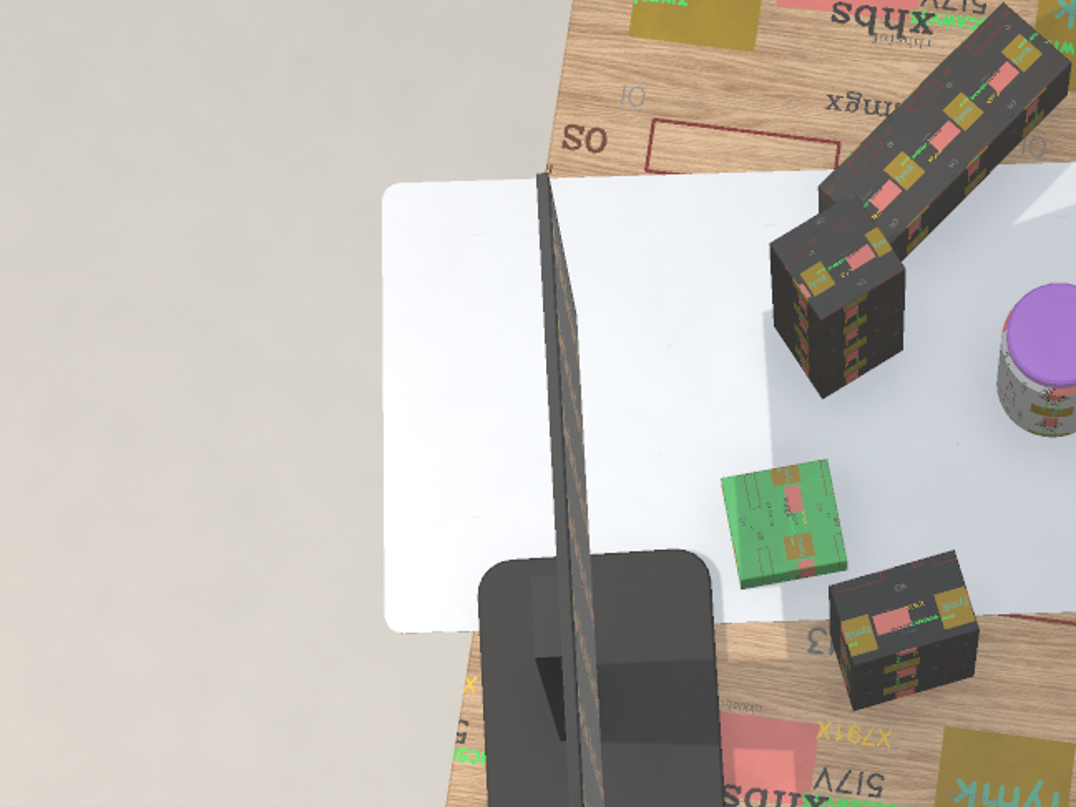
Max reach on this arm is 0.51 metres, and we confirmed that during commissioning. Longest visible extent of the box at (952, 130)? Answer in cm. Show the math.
Depth ~ 328.3 cm
Edges: (870, 213), (1045, 38)
Size in pixels = sqrt((1045 - 870)**2 + (213 - 38)**2) = 247 px
Focal length ~ 4490 px
Real size = depth * size in pixels / focal length = 328.3 * 247 / 4490 = 18.1 cm
